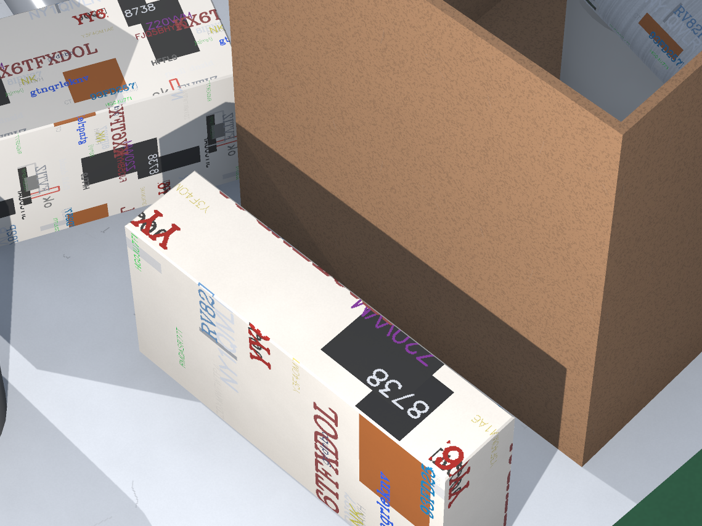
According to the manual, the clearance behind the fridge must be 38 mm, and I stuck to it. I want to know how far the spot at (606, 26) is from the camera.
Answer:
roughly 1156 mm
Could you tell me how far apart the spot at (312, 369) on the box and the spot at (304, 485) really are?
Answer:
roughly 89 mm
